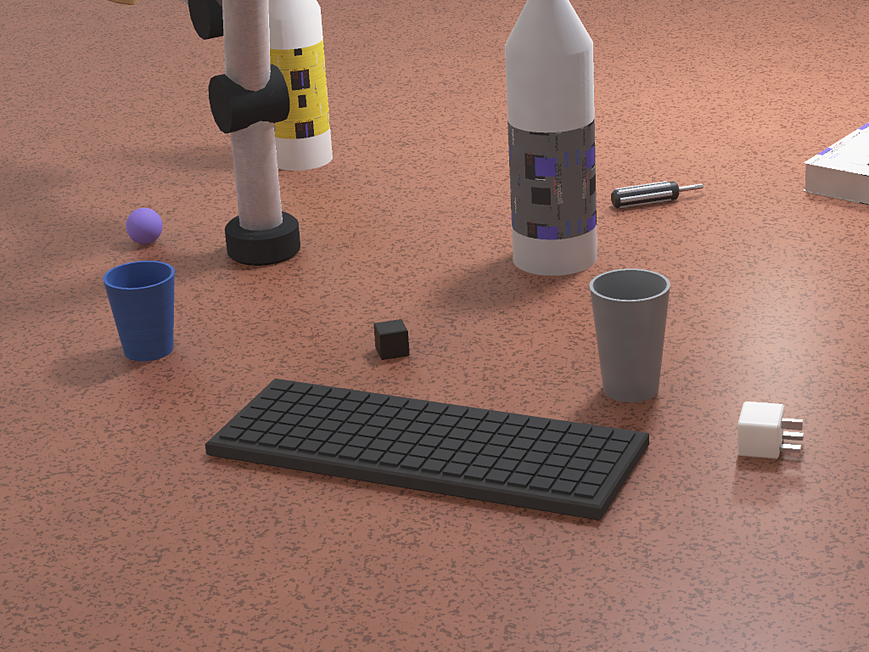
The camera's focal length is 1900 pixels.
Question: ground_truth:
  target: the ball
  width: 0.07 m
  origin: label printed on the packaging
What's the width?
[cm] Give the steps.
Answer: Actual size ≈ 7.0 cm (your figure)
Answer: 7.0 cm
